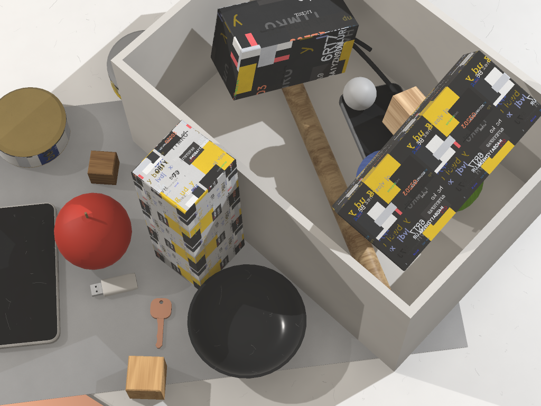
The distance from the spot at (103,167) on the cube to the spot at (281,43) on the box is 0.237 meters.
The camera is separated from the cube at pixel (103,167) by 1.197 meters.
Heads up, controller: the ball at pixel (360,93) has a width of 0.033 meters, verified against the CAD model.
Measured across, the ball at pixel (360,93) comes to 0.033 meters.
